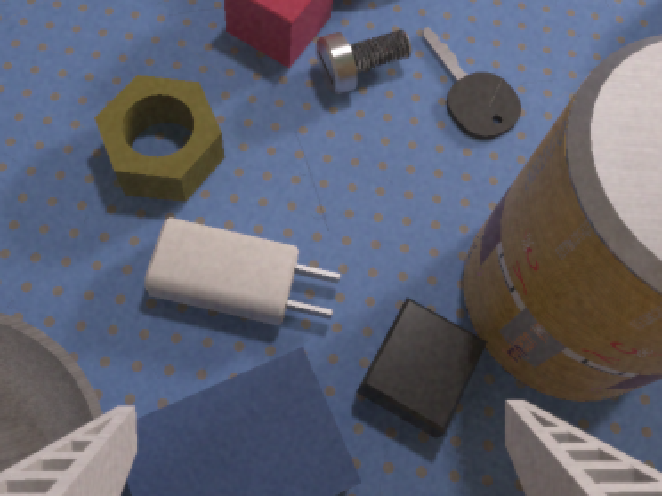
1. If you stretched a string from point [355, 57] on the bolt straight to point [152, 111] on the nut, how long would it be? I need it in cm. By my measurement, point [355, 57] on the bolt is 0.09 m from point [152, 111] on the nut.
9
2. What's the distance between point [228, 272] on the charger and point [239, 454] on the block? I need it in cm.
7.3
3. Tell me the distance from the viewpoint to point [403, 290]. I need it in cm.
31
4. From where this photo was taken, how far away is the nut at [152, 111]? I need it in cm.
31.6
